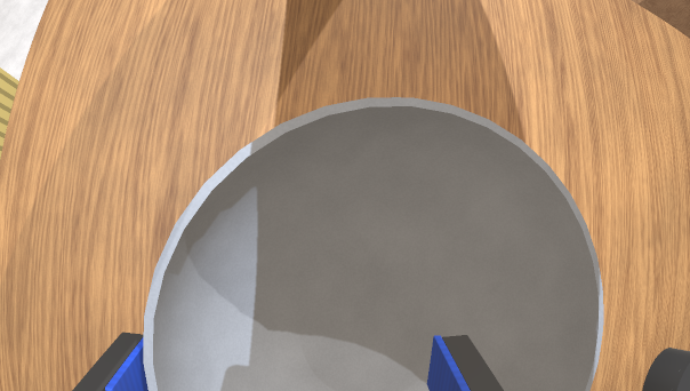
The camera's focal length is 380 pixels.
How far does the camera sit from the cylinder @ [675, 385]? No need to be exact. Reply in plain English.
It's about 6 inches away.
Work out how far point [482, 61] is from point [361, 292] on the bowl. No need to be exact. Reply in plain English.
Looks like 5 inches.
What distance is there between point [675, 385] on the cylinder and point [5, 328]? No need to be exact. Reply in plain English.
Somewhere around 14 inches.
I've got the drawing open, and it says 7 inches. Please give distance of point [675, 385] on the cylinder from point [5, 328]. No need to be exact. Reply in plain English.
That's given as 7 inches.
